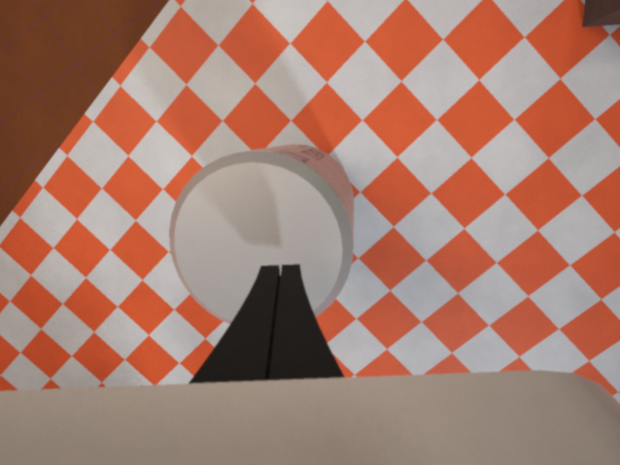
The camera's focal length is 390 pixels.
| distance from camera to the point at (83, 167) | 265 mm. |
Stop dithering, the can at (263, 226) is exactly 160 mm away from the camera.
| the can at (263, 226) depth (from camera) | 160 mm. |
